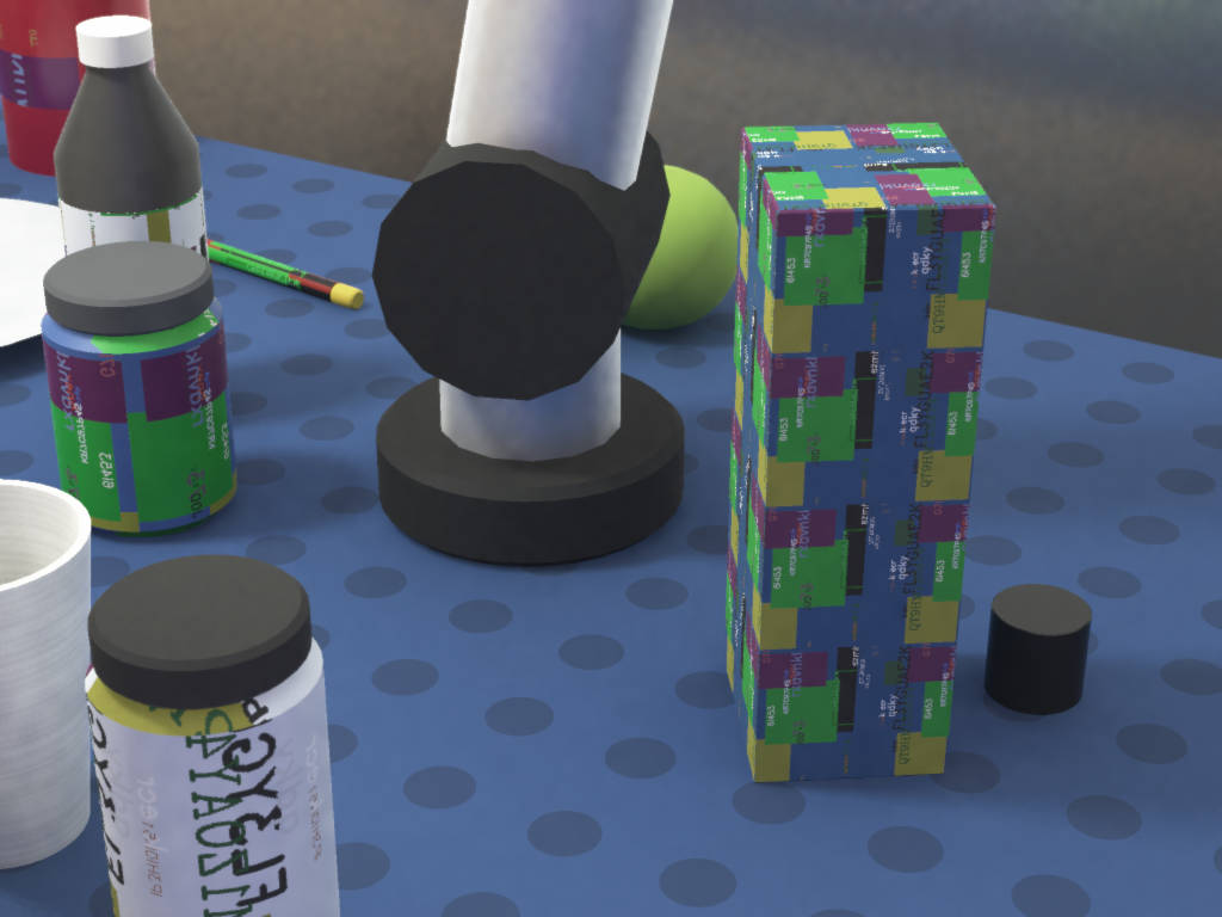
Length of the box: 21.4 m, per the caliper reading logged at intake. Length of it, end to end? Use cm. Roughly 21.4 cm. The 21.4 m figure must have the wrong number or unit.
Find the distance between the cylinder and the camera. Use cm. approx. 74.3 cm
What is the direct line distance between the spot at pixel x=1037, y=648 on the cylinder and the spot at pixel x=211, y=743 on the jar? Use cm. approx. 31.2 cm
